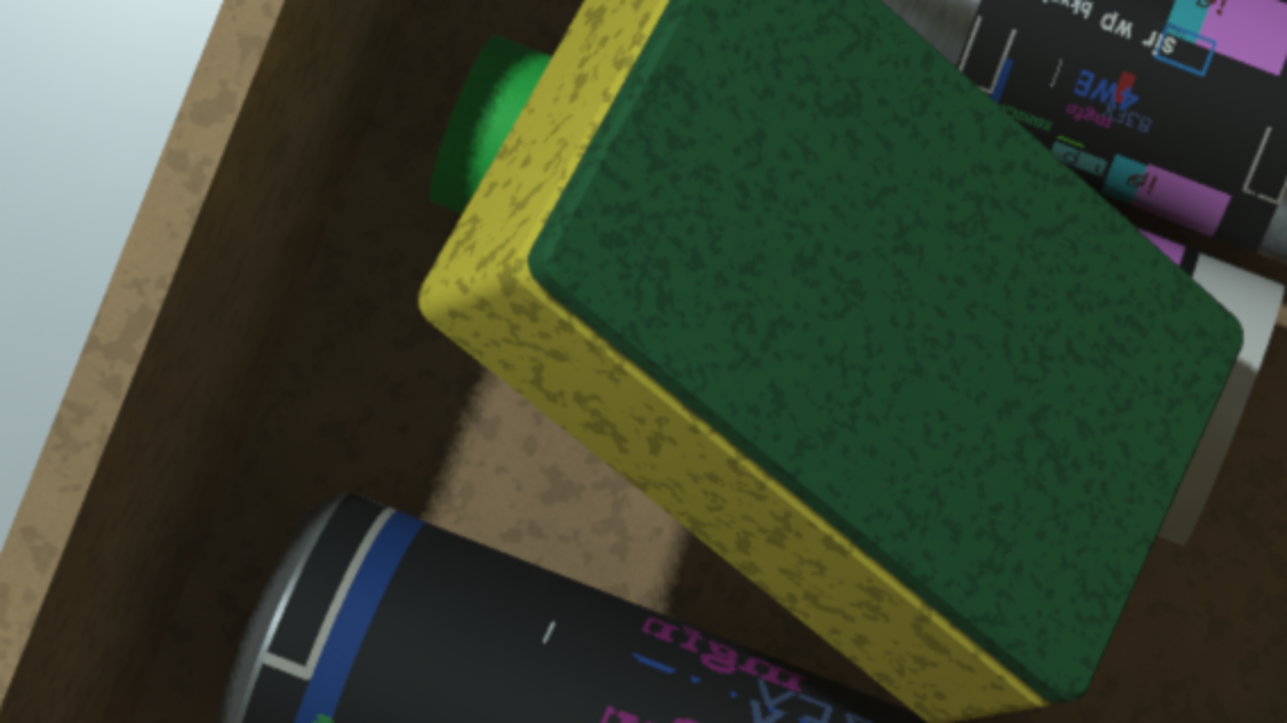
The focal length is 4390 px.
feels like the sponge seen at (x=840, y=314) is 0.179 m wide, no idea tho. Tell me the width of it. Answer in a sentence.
The width across the sponge seen at (x=840, y=314) works out to 0.078 m.

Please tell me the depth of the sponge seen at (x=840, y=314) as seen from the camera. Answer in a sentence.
The camera depth at the sponge seen at (x=840, y=314) is 0.632 m.

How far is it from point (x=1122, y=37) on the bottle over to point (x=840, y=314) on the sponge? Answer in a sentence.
The distance from point (x=1122, y=37) on the bottle to point (x=840, y=314) on the sponge is 0.101 m.

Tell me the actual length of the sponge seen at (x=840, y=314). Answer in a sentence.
Along its longest axis, the sponge seen at (x=840, y=314) measures 0.115 m.

